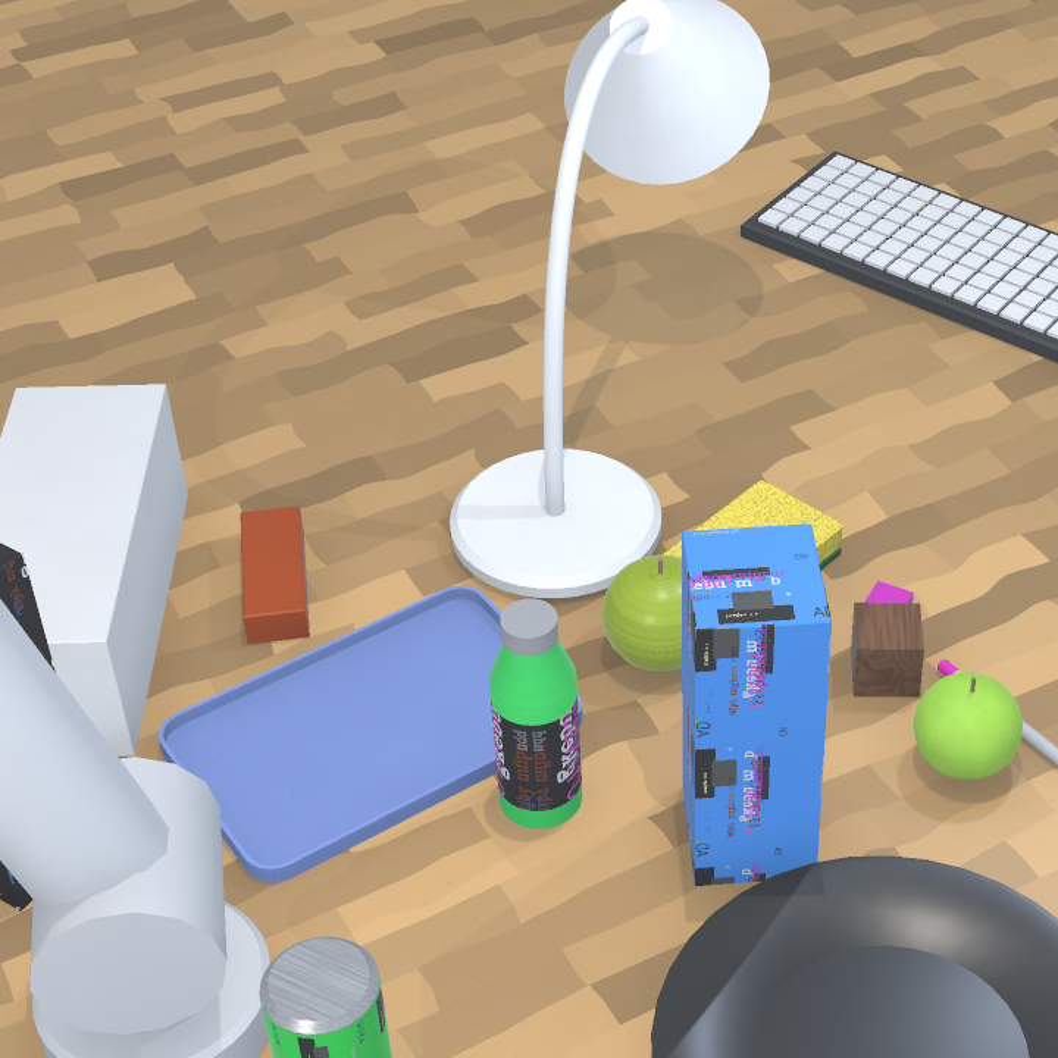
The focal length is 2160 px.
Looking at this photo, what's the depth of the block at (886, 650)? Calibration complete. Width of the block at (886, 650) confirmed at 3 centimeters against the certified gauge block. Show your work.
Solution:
Real size ≈ 3.0 cm (your figure)
Edge pixels: (851, 649), (923, 649)
Apparent size = 923 - 851 = 72 px
Distance = focal length · real size / apparent size = 2160 · 3.0 / 72 = 90.0 cm
